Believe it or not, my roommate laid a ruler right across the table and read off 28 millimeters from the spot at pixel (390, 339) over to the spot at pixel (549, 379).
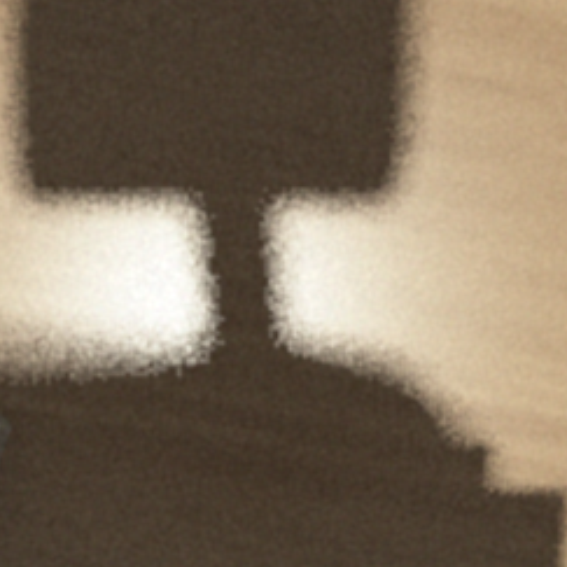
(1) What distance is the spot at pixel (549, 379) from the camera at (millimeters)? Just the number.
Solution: 163
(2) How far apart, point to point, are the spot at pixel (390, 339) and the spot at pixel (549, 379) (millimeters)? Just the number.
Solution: 28
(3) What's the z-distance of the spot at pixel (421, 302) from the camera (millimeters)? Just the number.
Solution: 161
